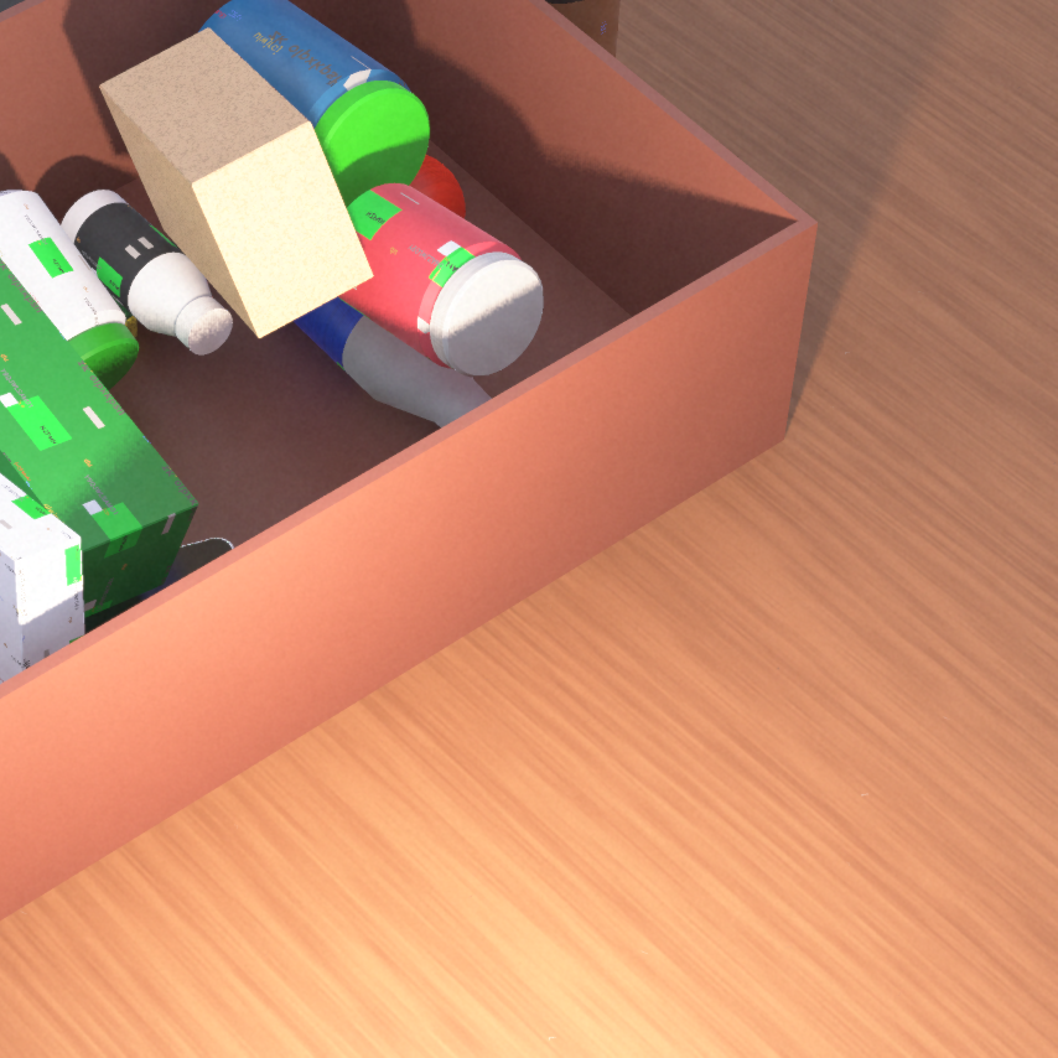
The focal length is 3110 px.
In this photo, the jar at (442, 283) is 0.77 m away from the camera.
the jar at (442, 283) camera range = 0.77 m
